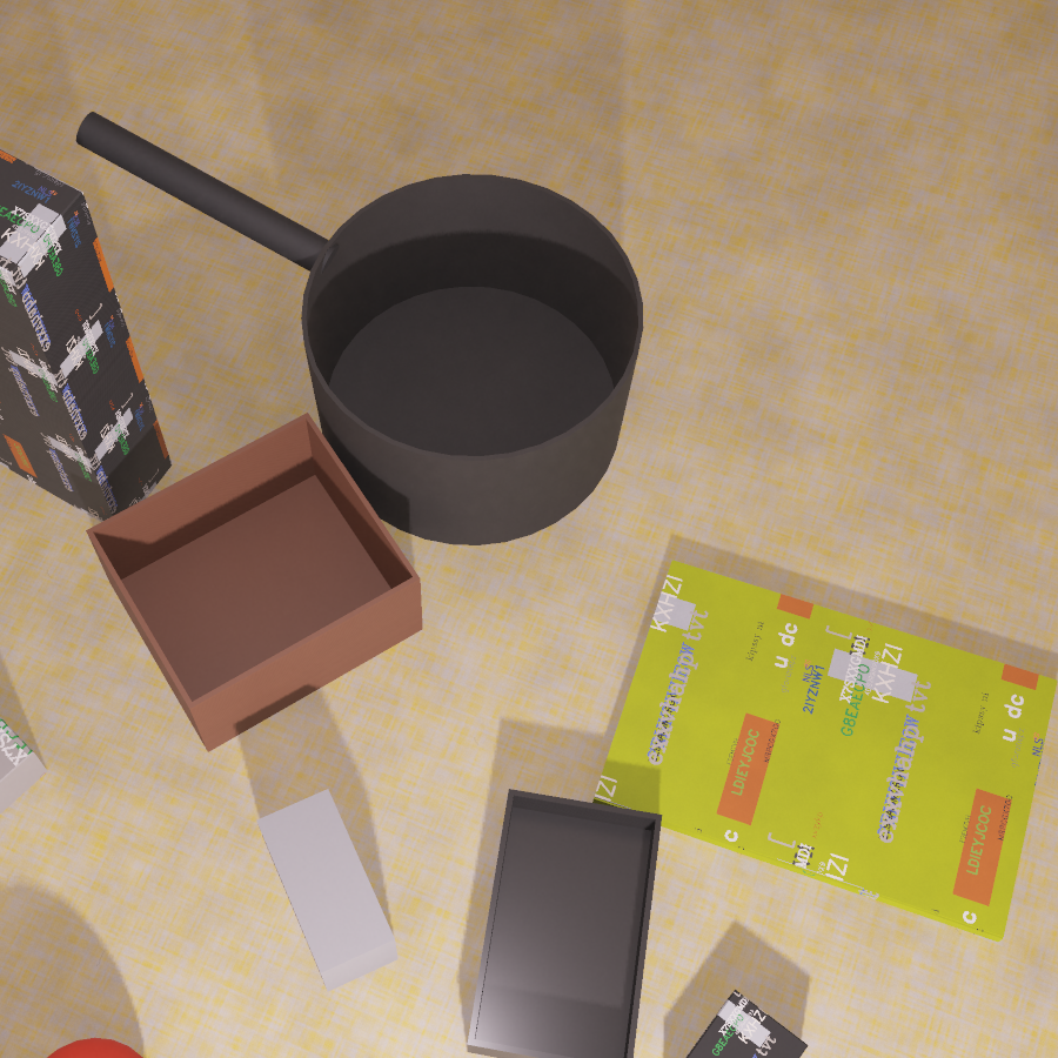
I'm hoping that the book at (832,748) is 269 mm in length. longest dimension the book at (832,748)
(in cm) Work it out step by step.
Distance ~ 94.7 cm
Edges: (633, 681), (1029, 811)
Apparent size = sqrt((1029 - 633)**2 + (811 - 681)**2) = 417 px
Focal length ~ 1640 px
Physical size = distance * apparent size / focal length = 94.7 * 417 / 1640 = 24.1 cm
